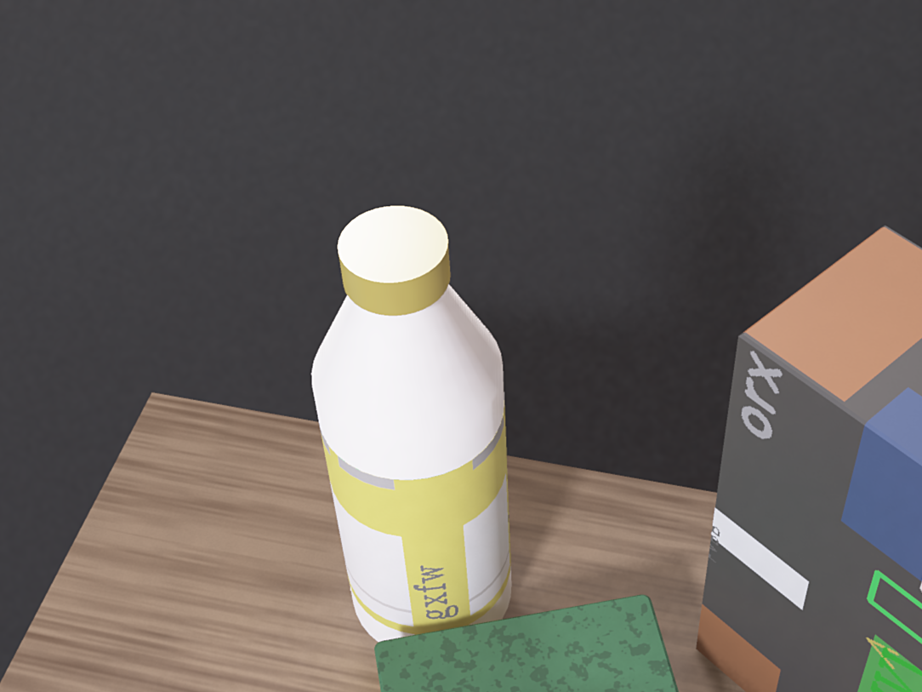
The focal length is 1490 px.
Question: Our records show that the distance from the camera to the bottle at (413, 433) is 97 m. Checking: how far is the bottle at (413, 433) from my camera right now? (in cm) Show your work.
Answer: 97 m can't be right, so I'll go by the picture.
Physical size ≈ 5.5 cm
Edge pixels: (322, 435), (503, 402)
Size in the image = √((503 - 322)² + (435 - 402)²) = 184 px
Depth = focal length × physical size / size in the image = 1490 × 5.5 / 184 = 44.5 cm
